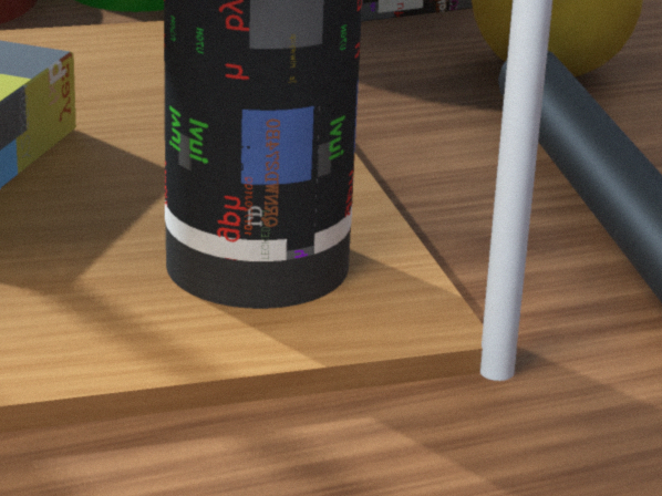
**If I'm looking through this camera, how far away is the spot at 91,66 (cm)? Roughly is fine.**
61 centimetres.

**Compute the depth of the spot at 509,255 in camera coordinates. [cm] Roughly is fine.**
42 centimetres.

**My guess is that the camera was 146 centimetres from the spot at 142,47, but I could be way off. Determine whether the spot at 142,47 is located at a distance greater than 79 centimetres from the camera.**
No.

